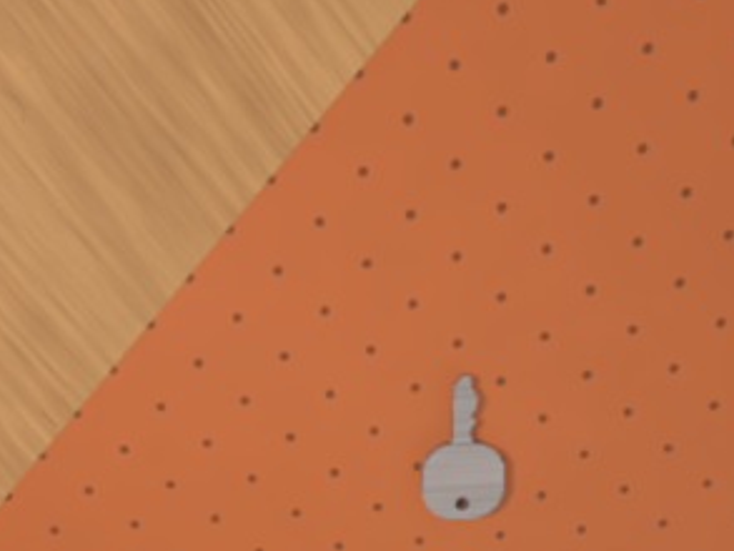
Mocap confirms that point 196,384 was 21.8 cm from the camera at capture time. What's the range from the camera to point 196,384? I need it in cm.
21.8 cm
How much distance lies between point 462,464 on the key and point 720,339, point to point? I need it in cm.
roughly 7.5 cm
